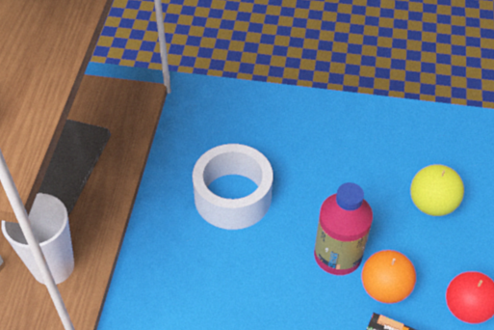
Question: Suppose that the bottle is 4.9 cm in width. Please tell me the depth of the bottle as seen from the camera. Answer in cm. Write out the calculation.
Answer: Physical span ≈ 4.9 cm (as stated)
Endpoints: (318, 222), (368, 235)
Span in the image = √((368 - 318)² + (235 - 222)²) = 52 px
Focal length ≈ 750 px
Distance = focal length · physical span / span in the image = 750 · 4.9 / 52 = 70.7 cm
